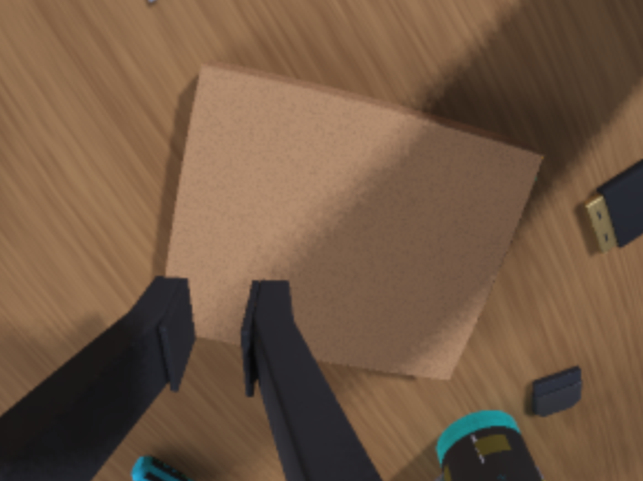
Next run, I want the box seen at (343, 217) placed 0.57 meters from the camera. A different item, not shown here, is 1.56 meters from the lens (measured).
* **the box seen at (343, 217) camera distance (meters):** 0.22
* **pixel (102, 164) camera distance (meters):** 0.229
